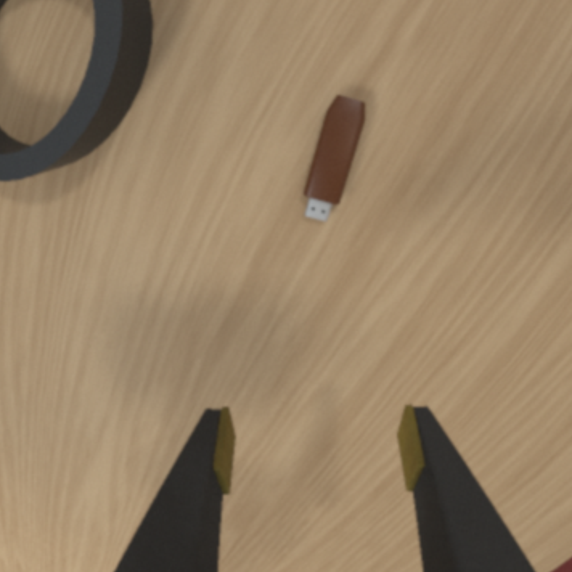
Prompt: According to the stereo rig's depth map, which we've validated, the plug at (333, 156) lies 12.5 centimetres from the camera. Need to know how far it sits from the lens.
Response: 12.5 centimetres

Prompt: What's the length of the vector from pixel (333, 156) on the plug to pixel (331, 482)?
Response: 14.9 centimetres

